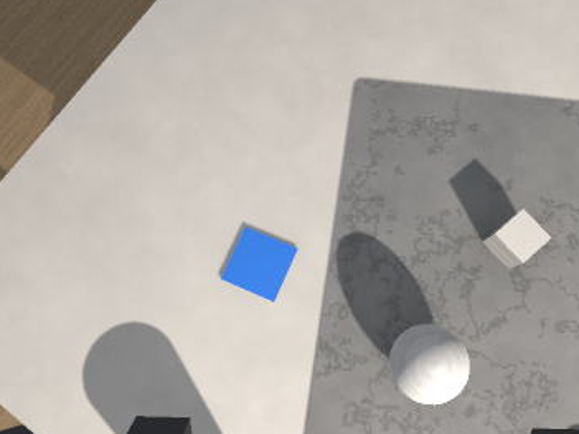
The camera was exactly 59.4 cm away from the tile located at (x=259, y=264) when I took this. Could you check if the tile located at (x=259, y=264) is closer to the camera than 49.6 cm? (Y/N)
N

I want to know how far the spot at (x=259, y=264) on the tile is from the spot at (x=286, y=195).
10.6 cm

